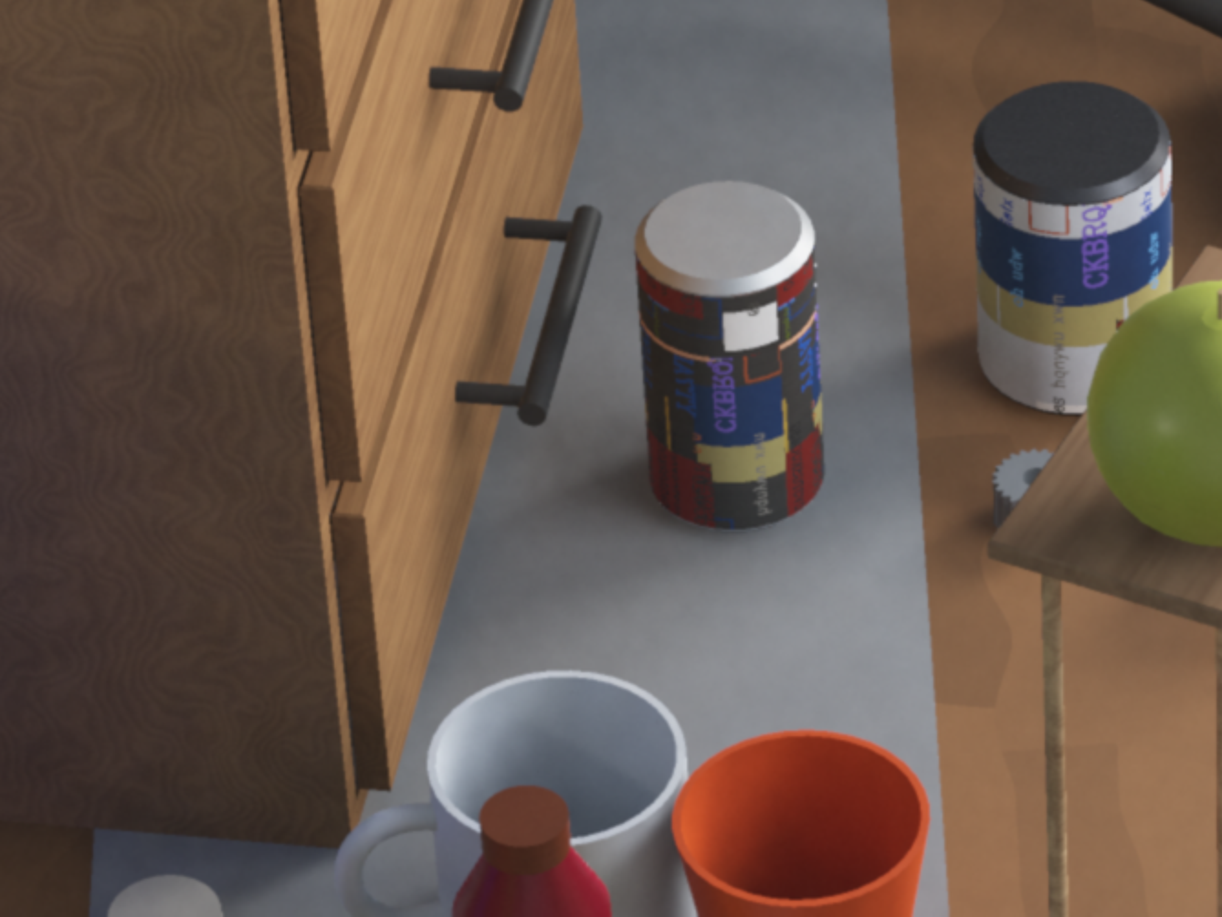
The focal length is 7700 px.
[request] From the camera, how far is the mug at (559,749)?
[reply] Approx. 2.72 meters
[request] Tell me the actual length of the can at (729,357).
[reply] Approx. 0.13 meters
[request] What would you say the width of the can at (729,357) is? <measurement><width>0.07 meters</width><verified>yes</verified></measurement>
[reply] 0.07 meters
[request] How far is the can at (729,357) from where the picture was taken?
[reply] Approx. 3.02 meters
